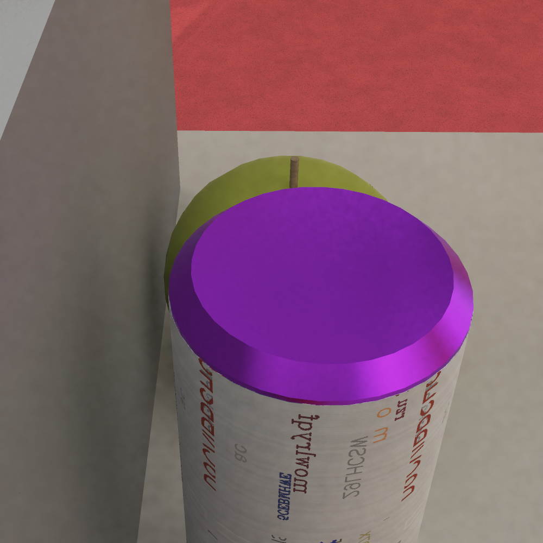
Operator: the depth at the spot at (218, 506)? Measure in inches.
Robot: 6.6 in
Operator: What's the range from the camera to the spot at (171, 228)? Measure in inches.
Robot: 13.8 in
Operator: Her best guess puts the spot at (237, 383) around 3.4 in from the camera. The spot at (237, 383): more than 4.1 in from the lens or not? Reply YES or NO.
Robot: YES
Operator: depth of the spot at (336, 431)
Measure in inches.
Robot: 5.6 in
